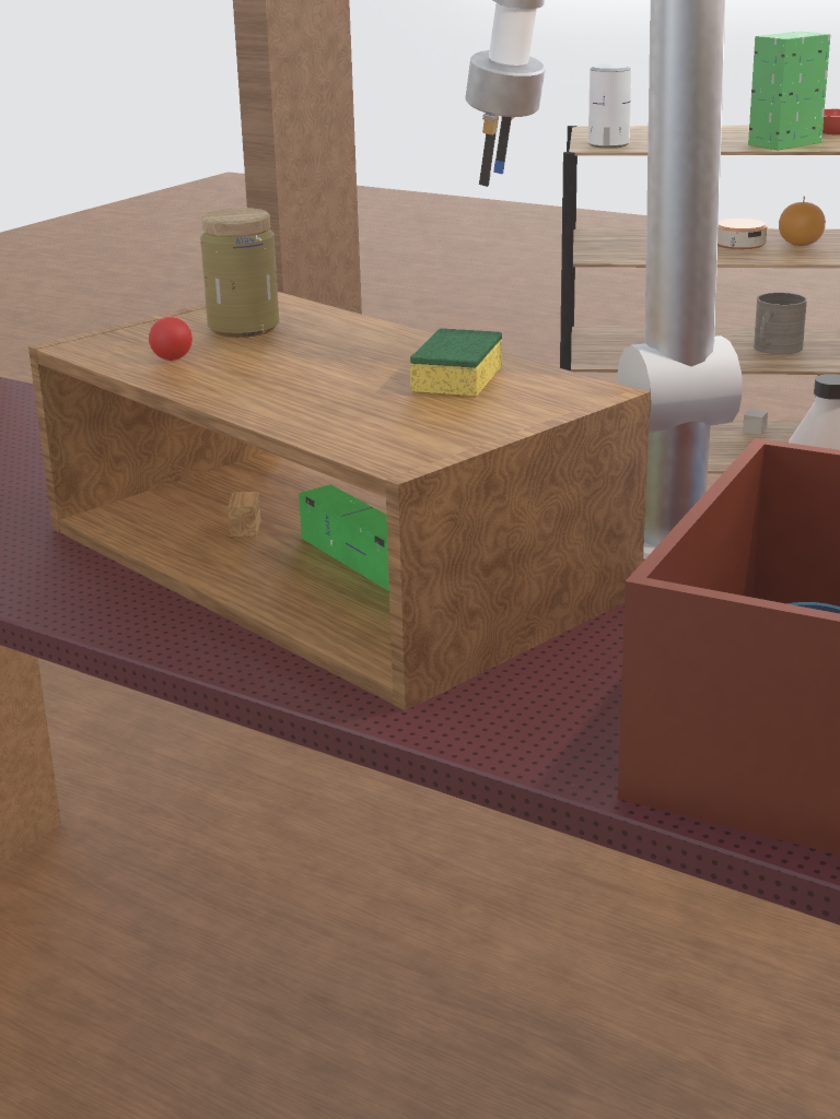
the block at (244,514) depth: 1.5m.
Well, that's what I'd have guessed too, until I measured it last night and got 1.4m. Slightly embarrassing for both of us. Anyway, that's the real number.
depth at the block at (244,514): 1.4m.
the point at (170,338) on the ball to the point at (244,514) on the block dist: 0.2m.
